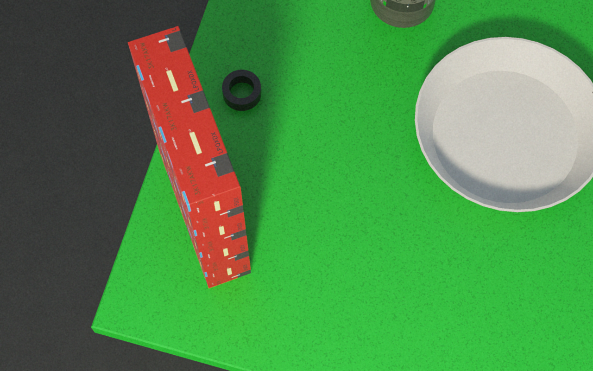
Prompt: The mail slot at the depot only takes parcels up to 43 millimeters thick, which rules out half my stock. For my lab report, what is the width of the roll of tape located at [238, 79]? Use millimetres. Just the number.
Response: 49

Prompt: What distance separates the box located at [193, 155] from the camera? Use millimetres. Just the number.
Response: 1057

